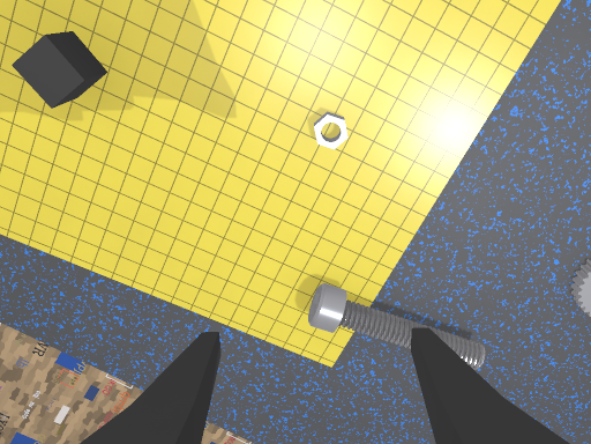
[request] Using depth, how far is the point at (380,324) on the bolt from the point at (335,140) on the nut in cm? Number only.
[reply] 13.1
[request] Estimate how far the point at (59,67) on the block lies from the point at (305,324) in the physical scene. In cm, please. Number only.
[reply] 23.2
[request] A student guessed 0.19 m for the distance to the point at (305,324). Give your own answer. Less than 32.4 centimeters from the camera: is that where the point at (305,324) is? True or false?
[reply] false
